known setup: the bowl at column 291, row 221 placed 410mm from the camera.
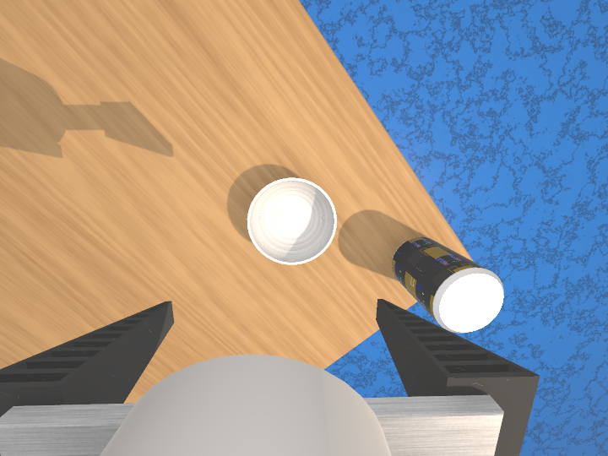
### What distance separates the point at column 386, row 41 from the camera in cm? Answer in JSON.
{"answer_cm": 112.7}

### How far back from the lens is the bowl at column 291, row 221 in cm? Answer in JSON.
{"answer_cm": 41}

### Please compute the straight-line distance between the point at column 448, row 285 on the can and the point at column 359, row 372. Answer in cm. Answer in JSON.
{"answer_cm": 156.1}

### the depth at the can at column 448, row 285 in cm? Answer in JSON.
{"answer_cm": 30.8}

